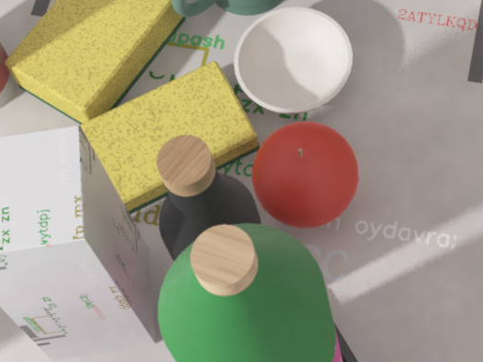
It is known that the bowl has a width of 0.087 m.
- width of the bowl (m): 0.087
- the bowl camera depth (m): 1.039
